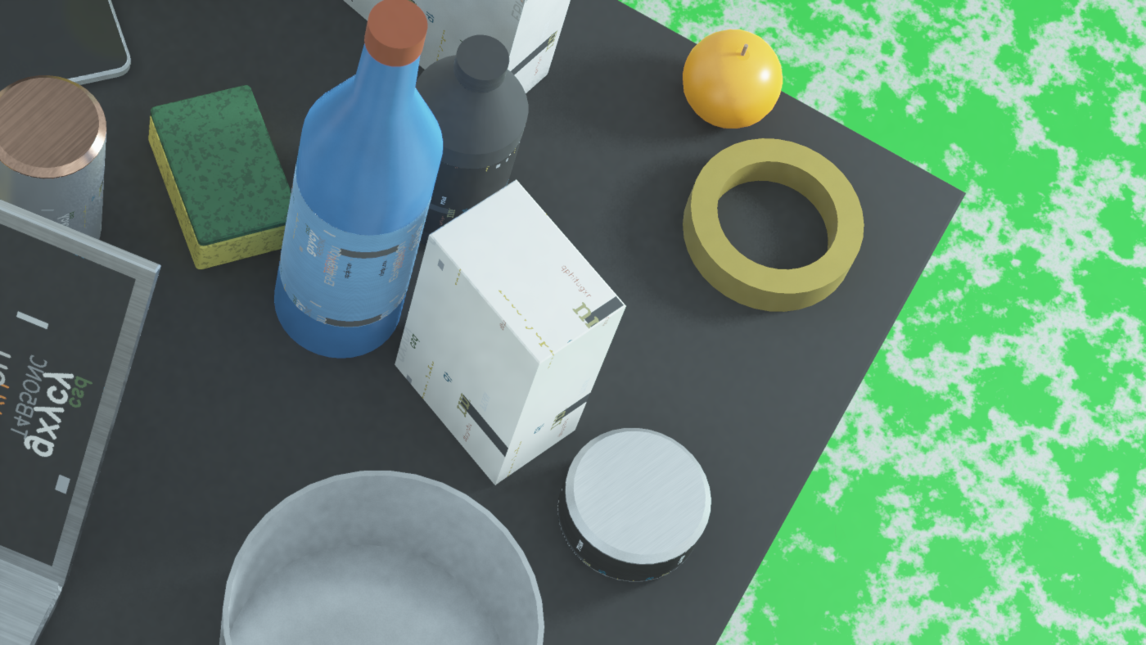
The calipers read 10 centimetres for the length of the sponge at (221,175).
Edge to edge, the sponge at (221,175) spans 7 centimetres.
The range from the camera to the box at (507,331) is 147 centimetres.
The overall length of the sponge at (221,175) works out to 10 centimetres.
